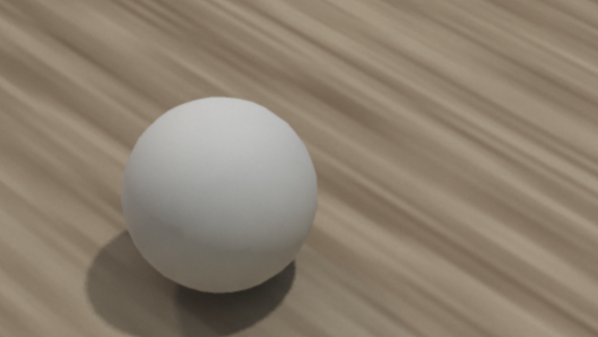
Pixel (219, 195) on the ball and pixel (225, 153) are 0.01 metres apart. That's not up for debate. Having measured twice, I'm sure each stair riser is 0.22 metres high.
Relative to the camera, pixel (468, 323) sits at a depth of 0.382 metres.
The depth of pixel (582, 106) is 0.452 metres.
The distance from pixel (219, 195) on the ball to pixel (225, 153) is 0.01 metres.
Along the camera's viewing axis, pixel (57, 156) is 0.441 metres out.
